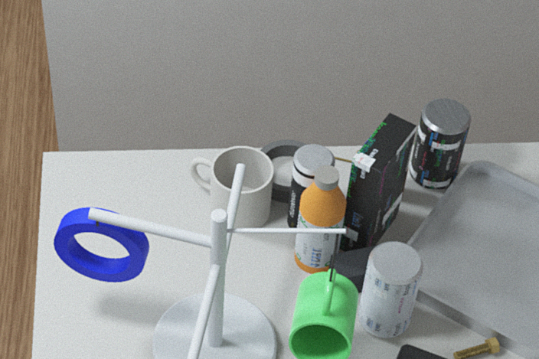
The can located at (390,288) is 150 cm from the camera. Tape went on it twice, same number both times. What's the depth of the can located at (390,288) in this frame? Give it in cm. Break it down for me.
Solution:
Depth = 150.0 cm (your figure)
There's nothing to calculate: the depth is 150.0 cm.
